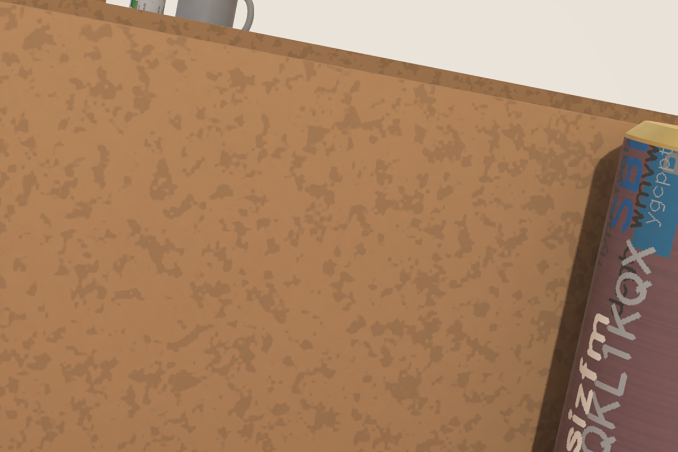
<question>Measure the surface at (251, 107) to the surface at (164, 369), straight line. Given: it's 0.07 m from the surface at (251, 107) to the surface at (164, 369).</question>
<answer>0.07 m</answer>
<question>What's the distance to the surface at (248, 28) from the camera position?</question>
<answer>about 2.18 m</answer>
